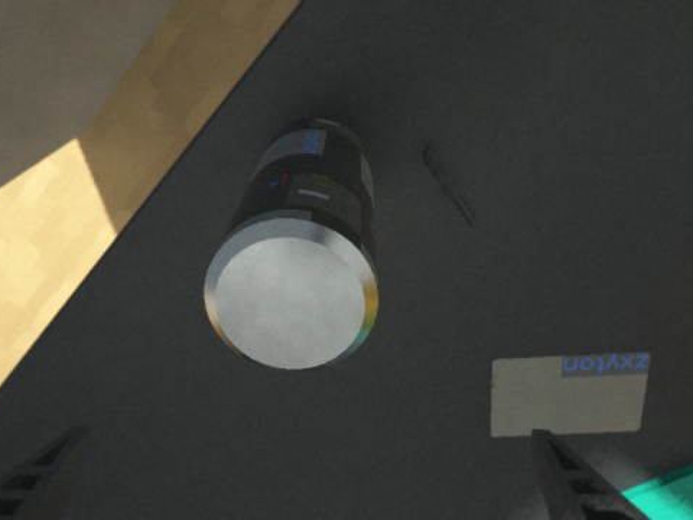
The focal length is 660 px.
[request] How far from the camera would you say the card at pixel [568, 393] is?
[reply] 14.5 in
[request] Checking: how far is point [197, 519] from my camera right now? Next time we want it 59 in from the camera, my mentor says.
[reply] 16.4 in
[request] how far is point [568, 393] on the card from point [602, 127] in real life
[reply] 5.9 in
